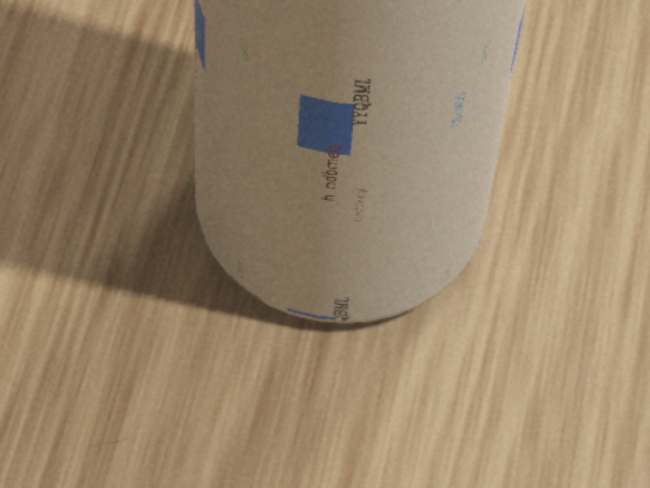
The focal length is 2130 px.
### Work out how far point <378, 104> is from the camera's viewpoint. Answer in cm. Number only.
32.3

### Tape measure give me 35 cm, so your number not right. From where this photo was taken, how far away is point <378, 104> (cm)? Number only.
35

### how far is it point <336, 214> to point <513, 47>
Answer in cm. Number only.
4.3

